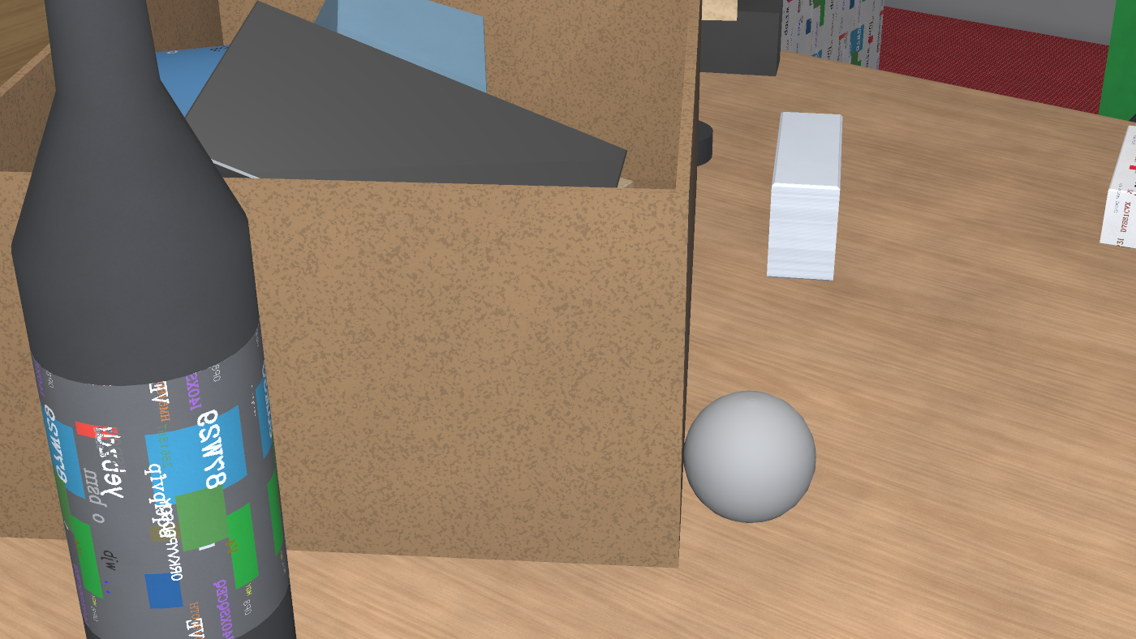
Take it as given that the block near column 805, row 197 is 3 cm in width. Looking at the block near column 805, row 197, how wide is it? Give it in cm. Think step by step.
True span = 3.0 cm (as stated)
Answer: 3.0 cm
